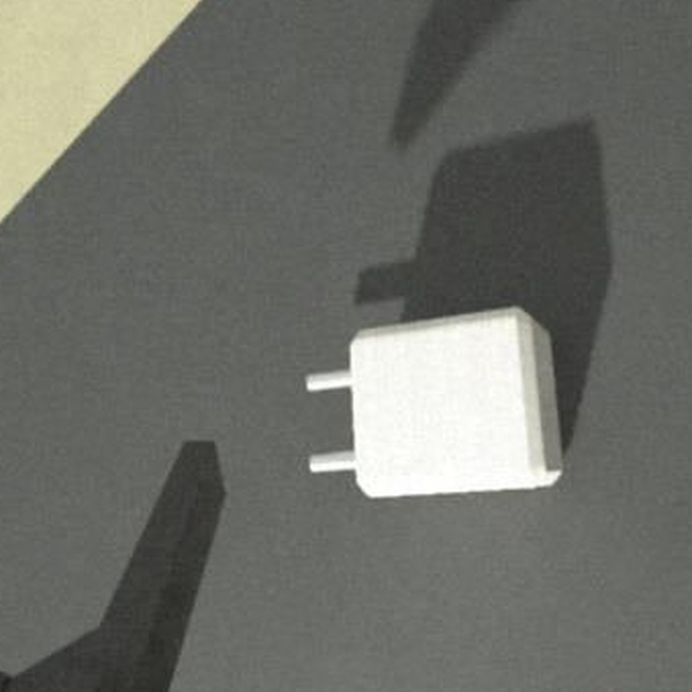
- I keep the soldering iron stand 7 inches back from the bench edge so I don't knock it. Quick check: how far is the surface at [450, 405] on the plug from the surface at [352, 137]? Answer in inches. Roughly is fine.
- 3 inches
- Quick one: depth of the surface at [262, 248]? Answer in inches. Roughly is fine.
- 8 inches
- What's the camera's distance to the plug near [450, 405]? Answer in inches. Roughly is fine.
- 6 inches
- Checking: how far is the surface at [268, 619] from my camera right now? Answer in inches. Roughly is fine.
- 7 inches
